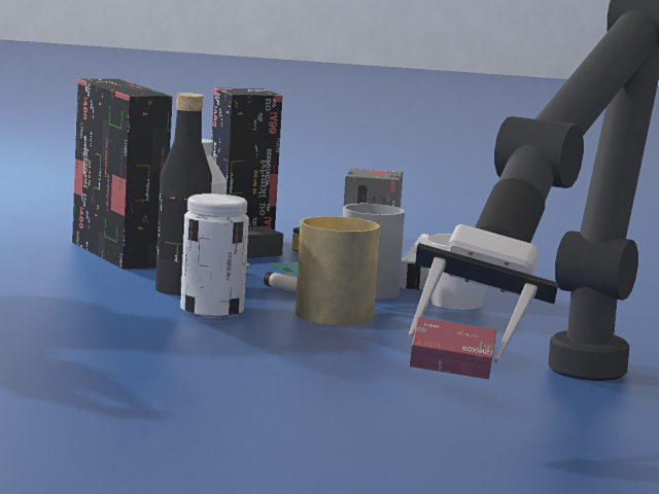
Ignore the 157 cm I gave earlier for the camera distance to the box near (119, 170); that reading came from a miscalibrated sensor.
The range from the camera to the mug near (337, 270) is 218 cm.
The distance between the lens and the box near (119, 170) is 241 cm.
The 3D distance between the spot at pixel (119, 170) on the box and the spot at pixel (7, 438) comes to 75 cm.
